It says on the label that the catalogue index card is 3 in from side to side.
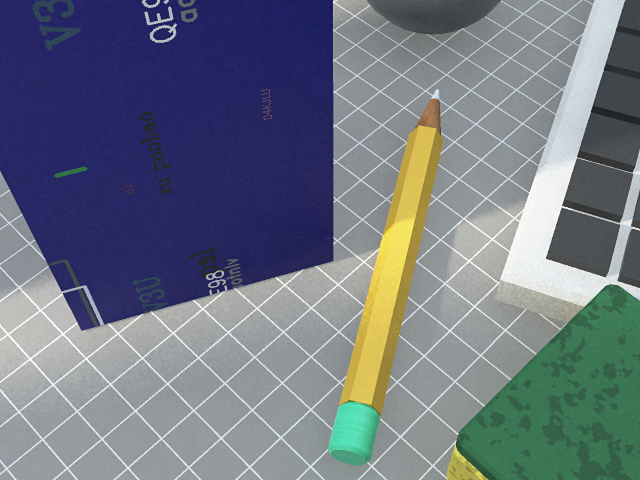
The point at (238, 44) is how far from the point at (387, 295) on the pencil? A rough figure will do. roughly 3 in
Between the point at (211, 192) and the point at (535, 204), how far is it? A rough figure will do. roughly 4 in
